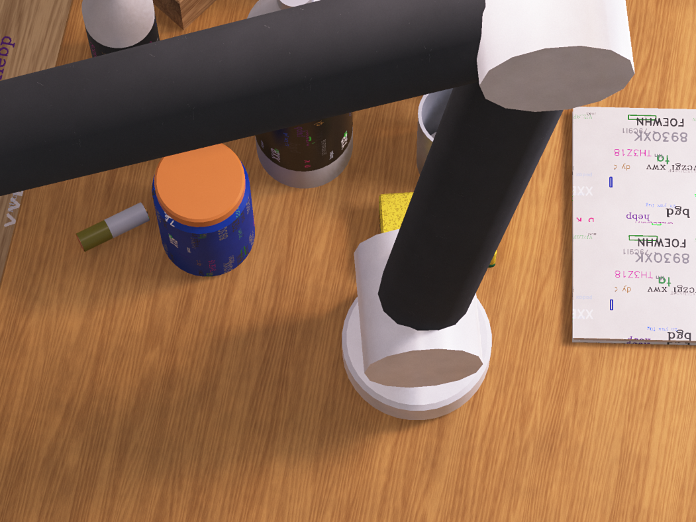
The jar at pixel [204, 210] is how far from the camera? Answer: Its depth is about 2.28 metres.
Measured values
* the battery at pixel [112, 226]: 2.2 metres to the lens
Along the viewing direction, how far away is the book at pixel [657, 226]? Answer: Depth: 2.2 metres.
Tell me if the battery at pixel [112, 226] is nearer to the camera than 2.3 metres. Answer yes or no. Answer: Yes
